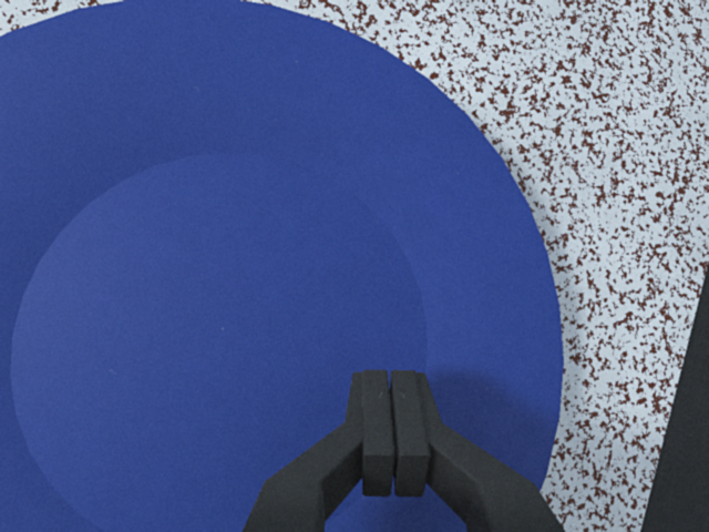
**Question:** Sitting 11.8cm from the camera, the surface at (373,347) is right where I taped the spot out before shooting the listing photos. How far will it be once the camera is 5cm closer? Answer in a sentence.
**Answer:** It works out to 6.8cm.

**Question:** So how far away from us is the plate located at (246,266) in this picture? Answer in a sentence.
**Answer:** That's 11.2cm.

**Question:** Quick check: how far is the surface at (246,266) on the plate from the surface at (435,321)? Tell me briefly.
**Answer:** 5.9cm

